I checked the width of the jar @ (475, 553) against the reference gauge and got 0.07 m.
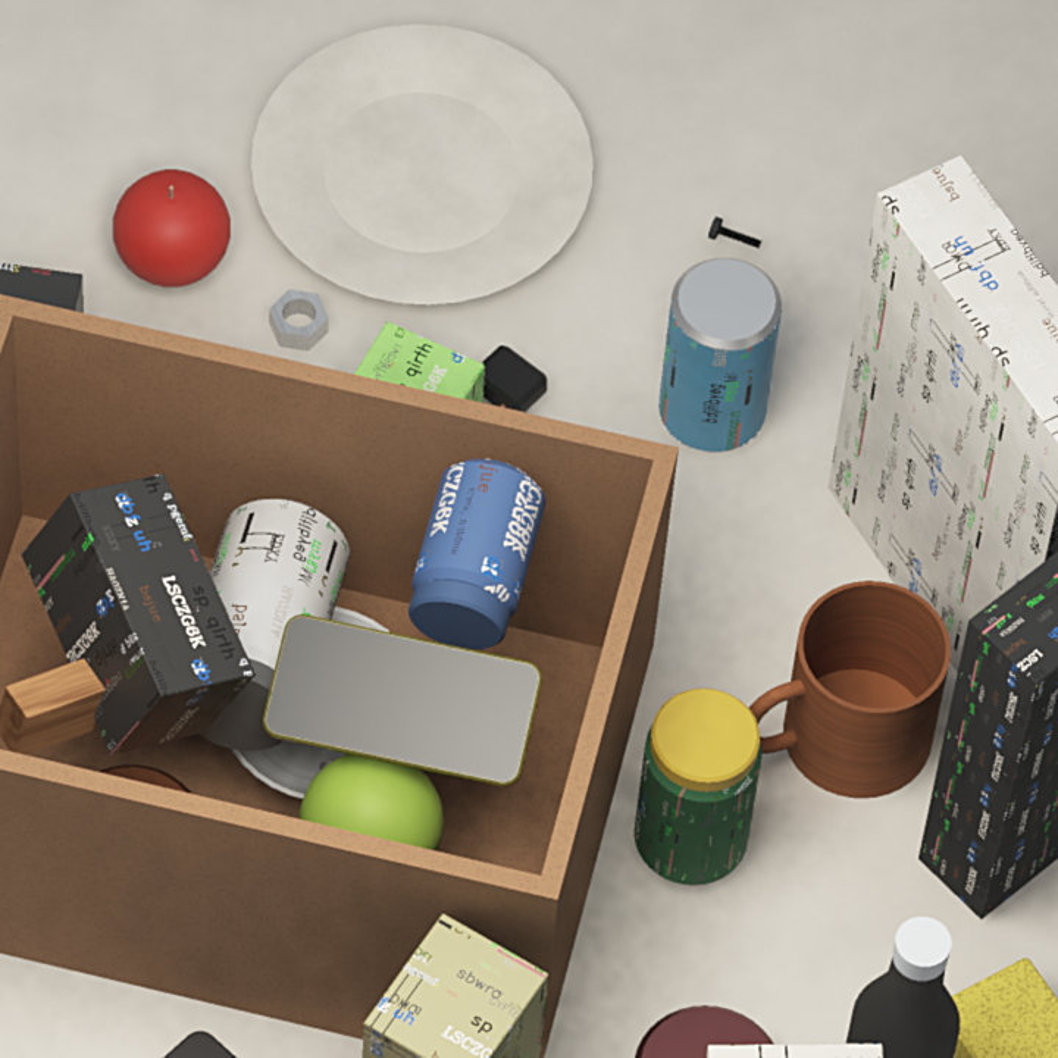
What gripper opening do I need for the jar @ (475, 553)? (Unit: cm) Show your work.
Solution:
Actual span = 7.0 cm (as stated)
Answer: 7.0 cm
